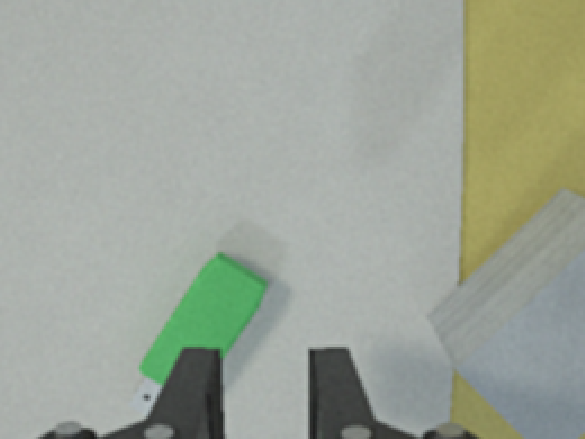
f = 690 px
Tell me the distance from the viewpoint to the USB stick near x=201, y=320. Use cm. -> 18
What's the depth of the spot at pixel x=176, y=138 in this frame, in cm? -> 17.7
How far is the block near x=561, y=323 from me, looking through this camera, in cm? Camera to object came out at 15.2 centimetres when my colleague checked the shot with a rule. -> 15.2
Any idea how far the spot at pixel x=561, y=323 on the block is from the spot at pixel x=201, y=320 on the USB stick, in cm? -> 9.1
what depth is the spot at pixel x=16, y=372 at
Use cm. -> 19.2
